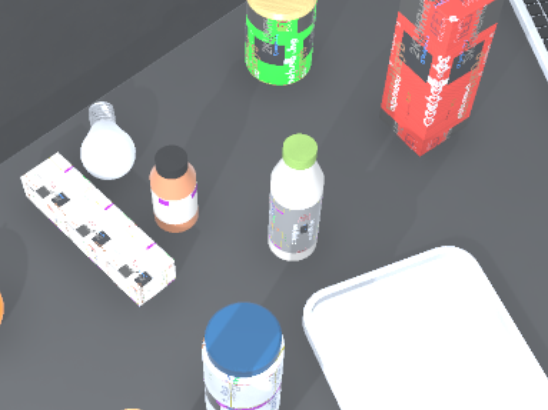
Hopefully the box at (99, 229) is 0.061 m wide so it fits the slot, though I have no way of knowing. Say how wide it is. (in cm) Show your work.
Depth ≈ 93.4 cm
Opposite edges: (78, 247), (116, 208)
Span in pixels = √((116 - 78)² + (247 - 208)²) = 54 px
Focal length ≈ 990 px
Physical span = depth × span in pixels / focal length = 93.4 × 54 / 990 = 5.1 cm
